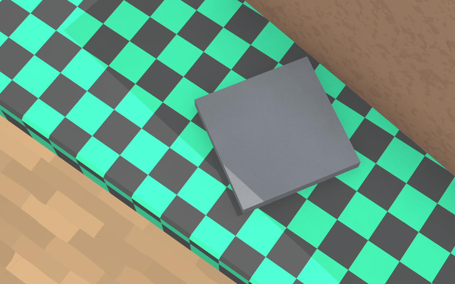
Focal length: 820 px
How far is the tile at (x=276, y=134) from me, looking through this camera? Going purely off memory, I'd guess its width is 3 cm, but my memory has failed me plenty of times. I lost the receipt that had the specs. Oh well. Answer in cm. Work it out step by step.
Physical size ≈ 6.3 cm
Endpoints: (218, 157), (333, 109)
Apparent size = √((333 - 218)² + (157 - 109)²) = 125 px
Depth = focal length · physical size / apparent size = 820 · 6.3 / 125 = 41.3 cm
